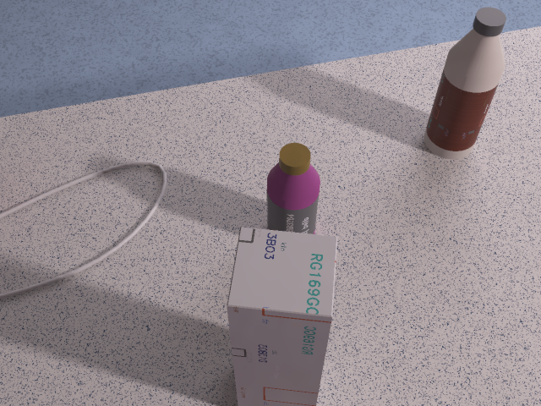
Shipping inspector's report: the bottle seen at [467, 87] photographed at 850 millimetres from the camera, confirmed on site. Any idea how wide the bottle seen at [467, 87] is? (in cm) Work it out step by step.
Distance from the camera ≈ 85.0 cm (from the question)
Edges: (442, 72), (494, 92)
Apparent span = √((494 − 442)² + (92 − 72)²) = 56 px
Focal length ≈ 650 px
Real span = distance from the camera × apparent span ÷ focal length = 85.0 × 56 ÷ 650 = 7.3 cm
